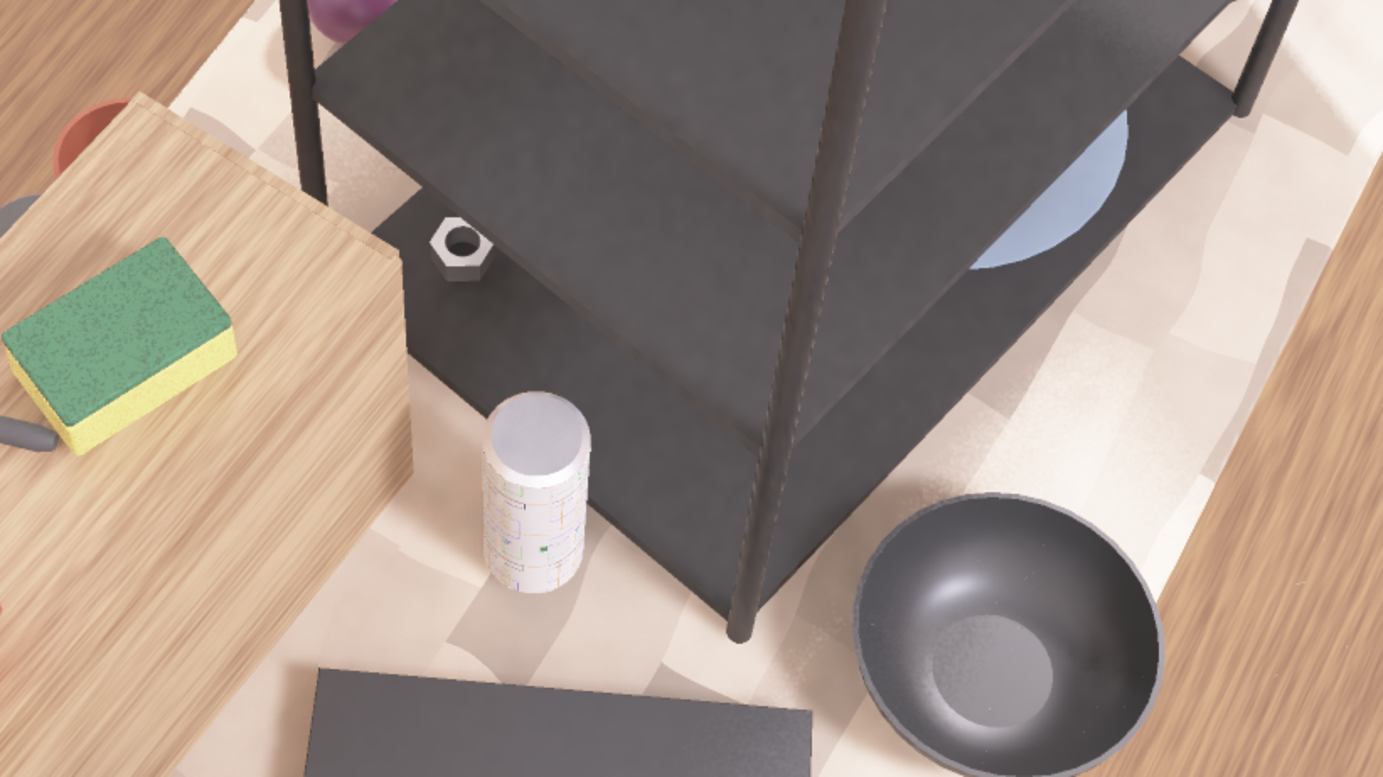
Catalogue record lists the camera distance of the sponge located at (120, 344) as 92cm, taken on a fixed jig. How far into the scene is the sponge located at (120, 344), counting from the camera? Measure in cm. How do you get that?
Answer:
Depth ≈ 92.0 cm (your figure)
No estimate is needed, so the answer is 92.0 cm.
